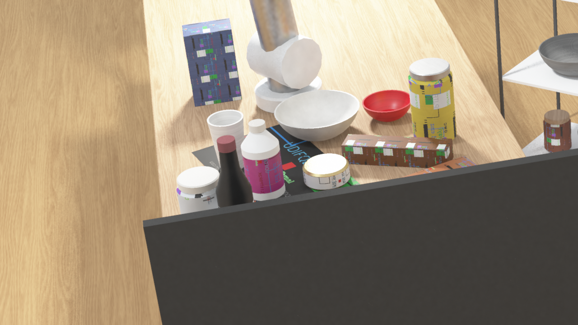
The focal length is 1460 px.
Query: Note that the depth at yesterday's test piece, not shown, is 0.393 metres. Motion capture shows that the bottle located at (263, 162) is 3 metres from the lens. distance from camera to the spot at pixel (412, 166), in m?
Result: The depth is 3.09 m.
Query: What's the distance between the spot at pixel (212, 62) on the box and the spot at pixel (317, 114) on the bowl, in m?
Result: 0.3 m
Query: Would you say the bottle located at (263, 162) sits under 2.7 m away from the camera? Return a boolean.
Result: false
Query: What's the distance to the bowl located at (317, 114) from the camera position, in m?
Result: 3.34 m from the camera.
